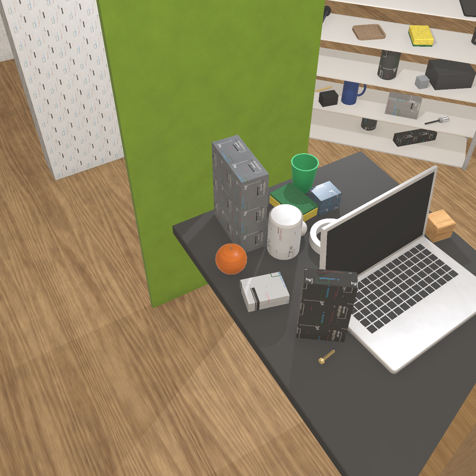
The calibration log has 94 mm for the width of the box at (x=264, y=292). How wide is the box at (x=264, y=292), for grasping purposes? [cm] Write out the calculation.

Physical size = 9.4 cm (as stated)
So the width is 9.4 cm.
